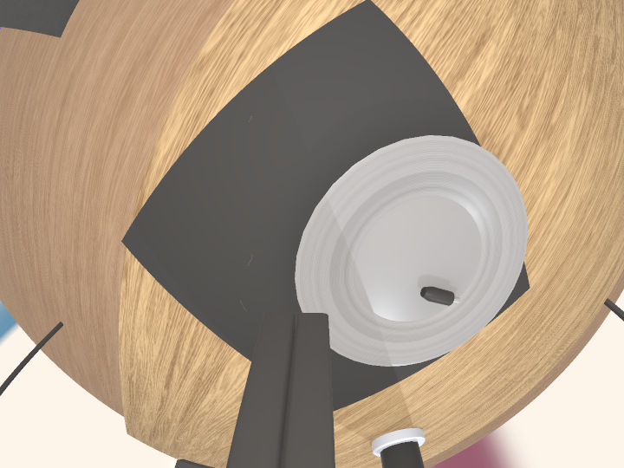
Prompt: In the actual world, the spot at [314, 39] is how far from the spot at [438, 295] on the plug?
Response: around 20.2 cm

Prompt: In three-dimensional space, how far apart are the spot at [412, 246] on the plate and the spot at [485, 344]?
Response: around 18 cm

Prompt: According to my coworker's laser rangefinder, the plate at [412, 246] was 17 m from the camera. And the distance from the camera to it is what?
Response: That 17 m doesn't fit this picture. I'd estimate 16.8 cm.

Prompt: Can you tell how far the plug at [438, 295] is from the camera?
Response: around 17 cm

